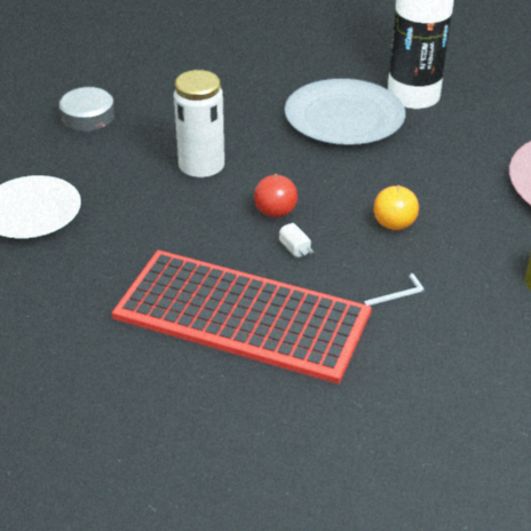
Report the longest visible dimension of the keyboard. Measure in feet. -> 1 foot
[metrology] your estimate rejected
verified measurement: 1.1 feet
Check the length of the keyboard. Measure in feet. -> 1.1 feet
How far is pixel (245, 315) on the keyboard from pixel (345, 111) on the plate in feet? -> 1.9 feet
